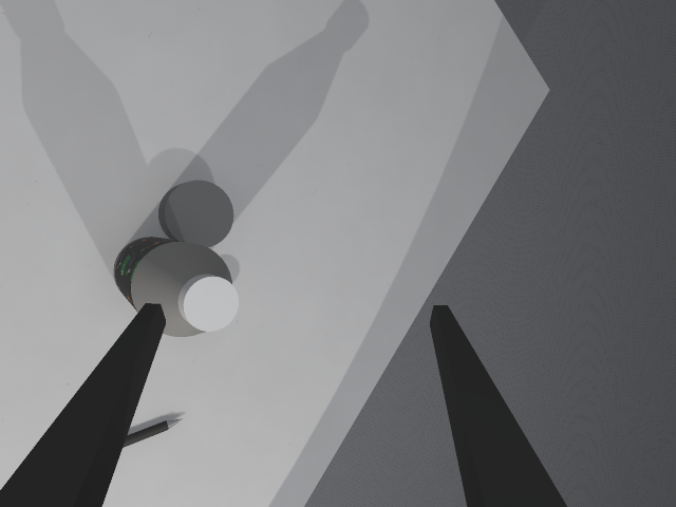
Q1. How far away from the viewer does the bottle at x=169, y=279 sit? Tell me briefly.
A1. Depth: 0.27 meters.

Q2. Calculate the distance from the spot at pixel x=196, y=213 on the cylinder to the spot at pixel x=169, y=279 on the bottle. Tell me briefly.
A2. Looks like 0.148 meters.

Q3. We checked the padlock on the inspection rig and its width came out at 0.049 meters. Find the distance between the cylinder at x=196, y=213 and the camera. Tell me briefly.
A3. Approximately 0.407 meters.

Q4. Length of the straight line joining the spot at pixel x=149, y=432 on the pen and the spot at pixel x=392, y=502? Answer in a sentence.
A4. The distance is about 1.503 meters.

